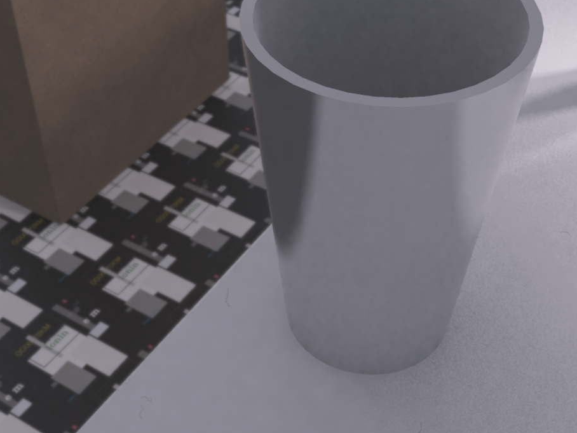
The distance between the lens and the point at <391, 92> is 0.267 m.
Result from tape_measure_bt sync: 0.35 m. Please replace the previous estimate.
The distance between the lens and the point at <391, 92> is 0.35 m.
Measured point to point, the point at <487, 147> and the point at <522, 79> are 0.021 m apart.
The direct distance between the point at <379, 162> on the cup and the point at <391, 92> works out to 0.082 m.
